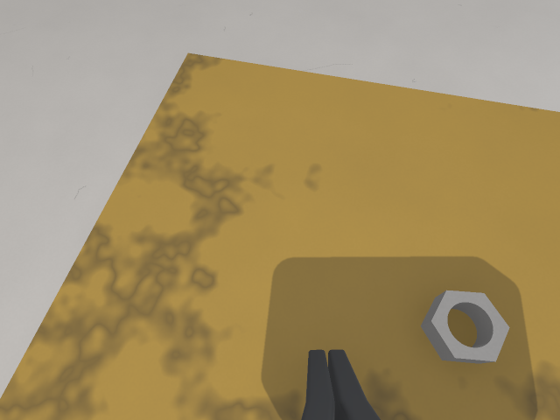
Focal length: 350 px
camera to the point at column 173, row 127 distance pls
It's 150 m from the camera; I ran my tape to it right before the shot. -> 150 m can't be right. It looks like about 154 mm.
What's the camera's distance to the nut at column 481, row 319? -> 108 mm
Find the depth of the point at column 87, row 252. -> 129 mm
